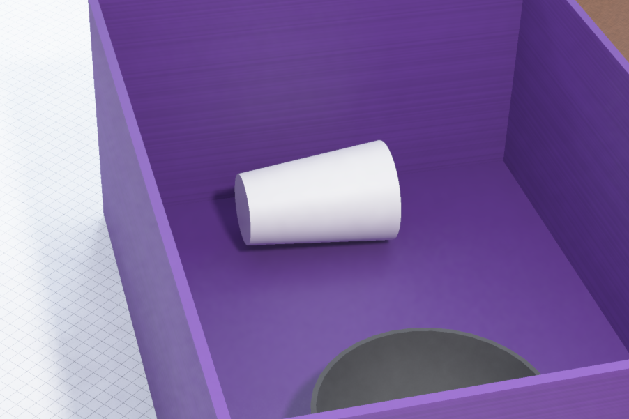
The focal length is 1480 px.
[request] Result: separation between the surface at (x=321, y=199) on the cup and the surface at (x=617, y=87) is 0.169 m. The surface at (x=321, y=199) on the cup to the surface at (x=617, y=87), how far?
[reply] The straight-line distance between the surface at (x=321, y=199) on the cup and the surface at (x=617, y=87) is 0.169 m.
